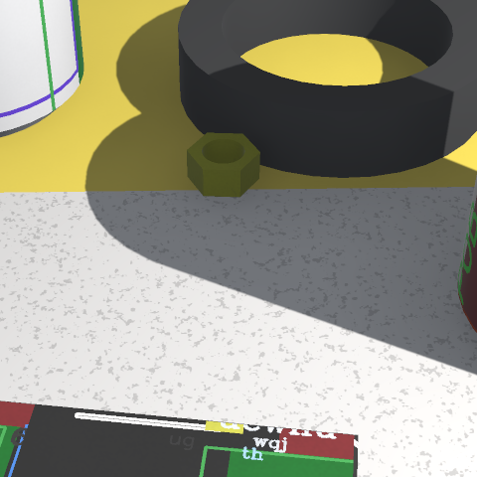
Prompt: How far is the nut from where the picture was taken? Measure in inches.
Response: 12.3in

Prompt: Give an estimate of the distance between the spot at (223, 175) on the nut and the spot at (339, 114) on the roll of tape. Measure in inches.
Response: 1.5in

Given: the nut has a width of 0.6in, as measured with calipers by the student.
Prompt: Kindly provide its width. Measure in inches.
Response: 0.6in

